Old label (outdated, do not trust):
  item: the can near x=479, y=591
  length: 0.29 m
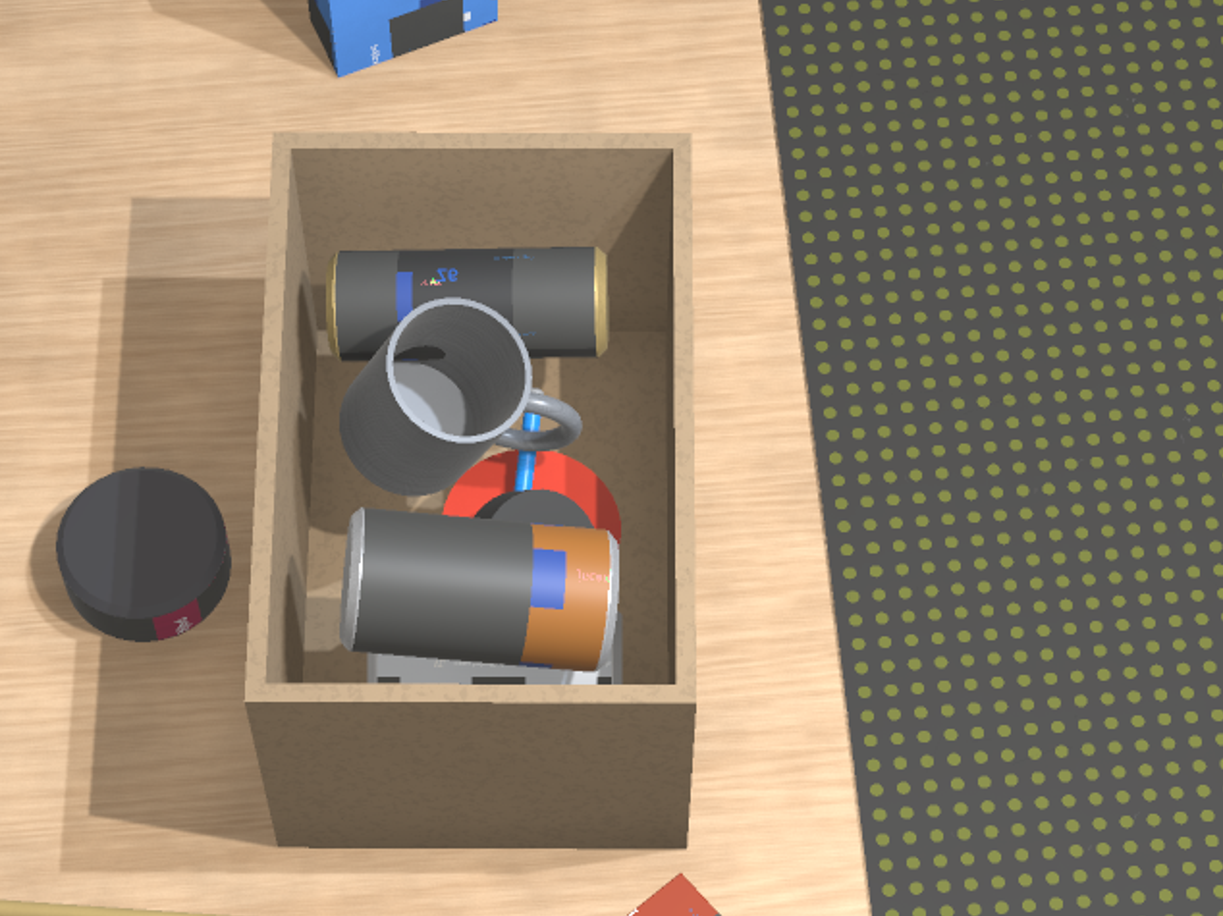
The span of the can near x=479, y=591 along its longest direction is 0.12 m.
